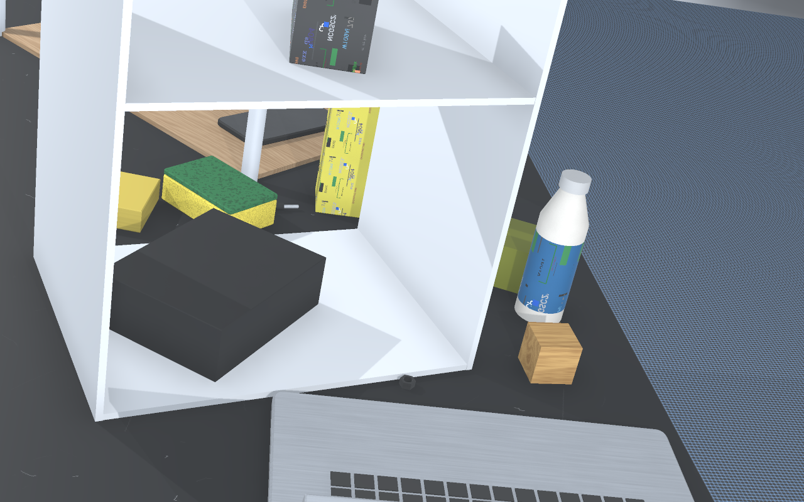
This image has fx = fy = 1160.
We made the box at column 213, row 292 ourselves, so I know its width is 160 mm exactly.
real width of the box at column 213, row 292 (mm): 160
